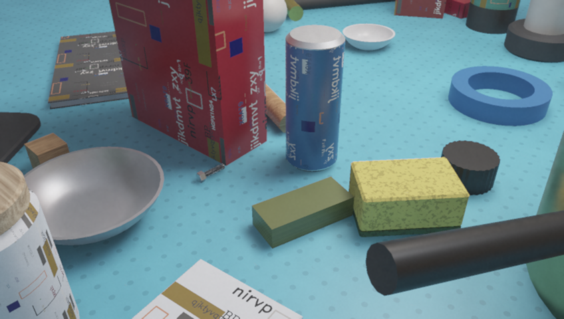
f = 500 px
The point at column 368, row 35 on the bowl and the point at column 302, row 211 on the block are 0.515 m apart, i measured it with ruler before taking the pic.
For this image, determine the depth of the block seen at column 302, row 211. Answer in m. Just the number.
0.457
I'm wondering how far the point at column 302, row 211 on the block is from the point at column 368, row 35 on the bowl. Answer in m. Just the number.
0.515
